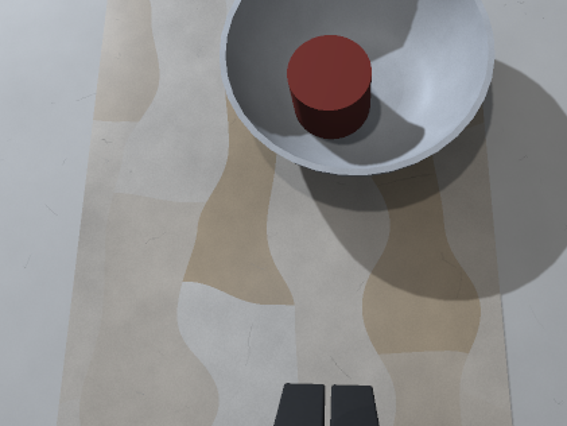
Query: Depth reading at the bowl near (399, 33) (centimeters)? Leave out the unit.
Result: 31
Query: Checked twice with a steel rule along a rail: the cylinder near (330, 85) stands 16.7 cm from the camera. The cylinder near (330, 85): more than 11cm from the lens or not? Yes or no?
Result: yes
